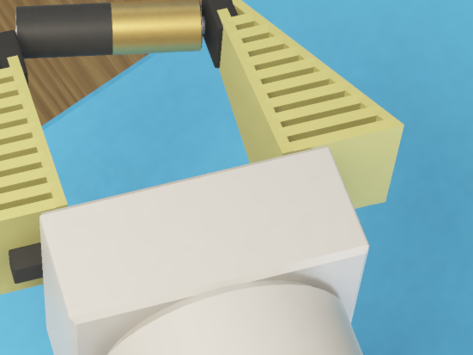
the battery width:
0.014 m.
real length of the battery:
0.051 m.
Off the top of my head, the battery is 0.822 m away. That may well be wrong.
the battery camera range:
0.488 m.
